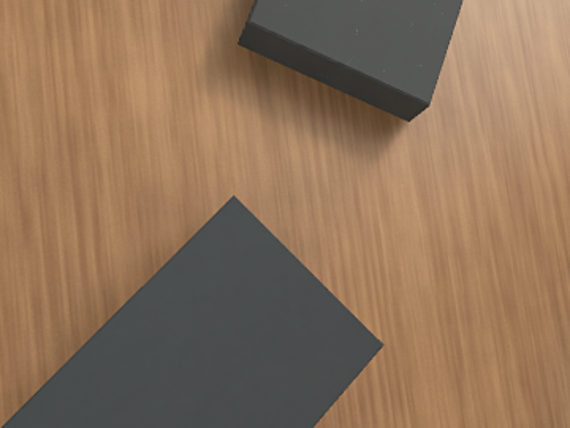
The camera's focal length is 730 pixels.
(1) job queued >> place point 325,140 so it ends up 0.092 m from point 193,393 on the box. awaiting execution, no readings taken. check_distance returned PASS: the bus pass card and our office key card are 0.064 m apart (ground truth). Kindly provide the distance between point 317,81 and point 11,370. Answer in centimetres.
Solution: 17.5cm
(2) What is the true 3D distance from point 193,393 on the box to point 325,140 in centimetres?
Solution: 12.7cm
